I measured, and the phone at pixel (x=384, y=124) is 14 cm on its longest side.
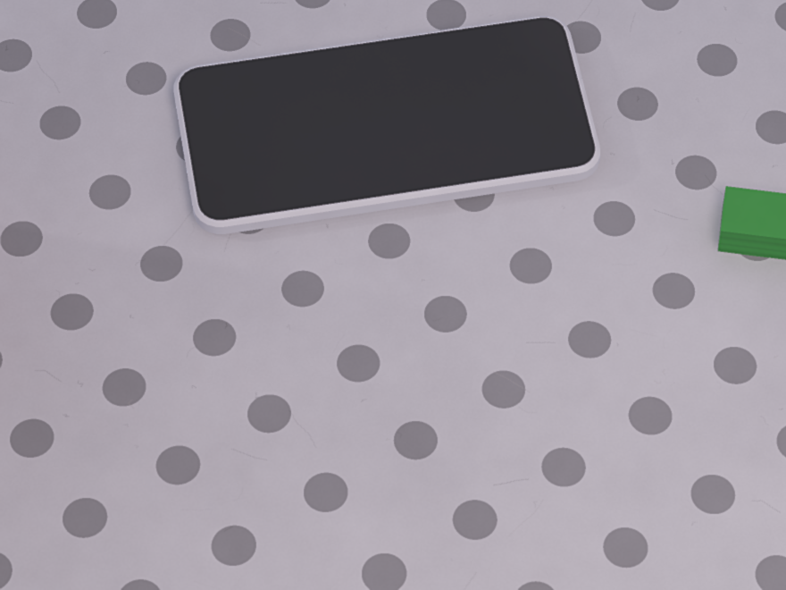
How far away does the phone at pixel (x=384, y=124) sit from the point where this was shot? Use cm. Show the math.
True span: about 14.0 cm, as given
Edge pixels: (184, 153), (585, 93)
Span in pixels = sqrt((585 - 184)^2 + (153 - 93)^2) = 405 px
Focal length: about 2900 px
Distance from the camera = focal length * true span / span in pixels = 2900 * 14.0 / 405 = 100.2 cm
